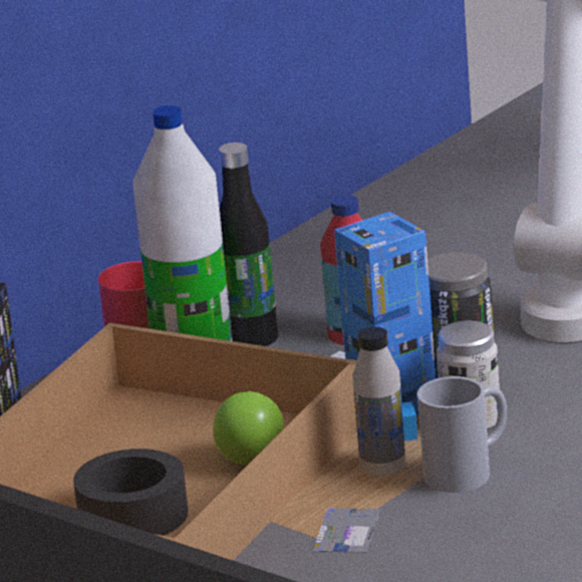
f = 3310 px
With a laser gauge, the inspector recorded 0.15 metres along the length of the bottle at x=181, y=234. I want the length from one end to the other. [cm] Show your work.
Real span = 15.0 cm (as stated)
So the length is 15.0 cm.
